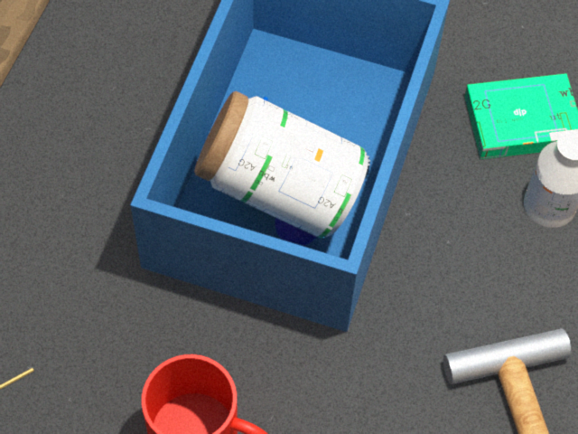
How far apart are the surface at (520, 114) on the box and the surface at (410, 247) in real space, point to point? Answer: 17.7 cm
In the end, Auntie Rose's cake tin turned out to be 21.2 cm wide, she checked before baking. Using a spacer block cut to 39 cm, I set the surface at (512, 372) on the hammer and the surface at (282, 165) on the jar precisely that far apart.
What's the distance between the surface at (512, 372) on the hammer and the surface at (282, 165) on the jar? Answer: 39 cm
